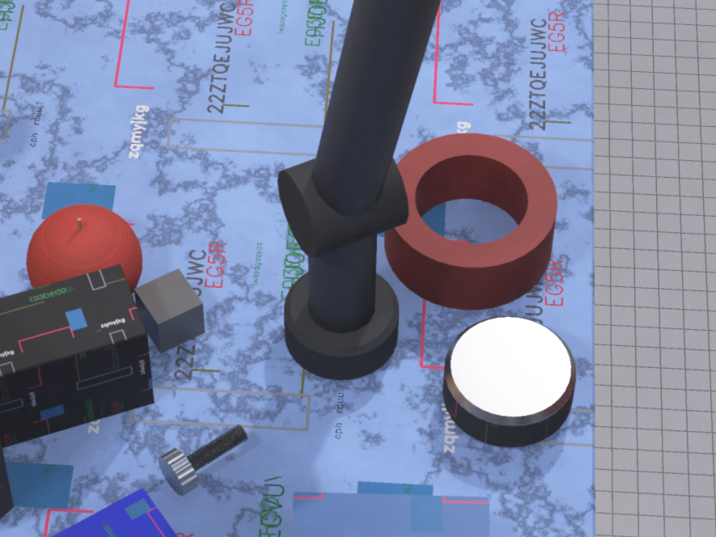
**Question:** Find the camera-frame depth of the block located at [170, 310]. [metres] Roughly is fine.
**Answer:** 1.5 m

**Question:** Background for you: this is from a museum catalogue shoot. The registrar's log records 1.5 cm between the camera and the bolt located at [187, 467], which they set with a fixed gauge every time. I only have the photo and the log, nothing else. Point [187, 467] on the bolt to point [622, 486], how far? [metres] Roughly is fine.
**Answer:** 0.9 m

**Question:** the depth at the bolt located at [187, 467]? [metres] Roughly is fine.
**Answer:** It looks closer to 1.5 m, so I'd double-check that 1.5 cm.

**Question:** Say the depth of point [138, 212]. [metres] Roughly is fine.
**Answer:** 1.6 m

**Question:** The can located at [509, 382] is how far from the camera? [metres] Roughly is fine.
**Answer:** 1.5 m

